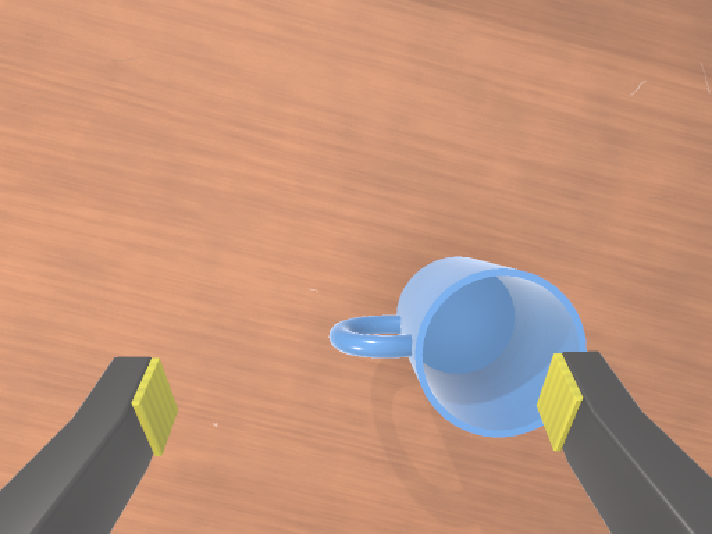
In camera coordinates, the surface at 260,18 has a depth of 0.26 m.
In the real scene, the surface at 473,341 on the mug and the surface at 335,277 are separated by 0.09 m, point to point.
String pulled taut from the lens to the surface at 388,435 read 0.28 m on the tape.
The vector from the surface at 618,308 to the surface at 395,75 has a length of 0.18 m.
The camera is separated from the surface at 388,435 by 0.28 m.
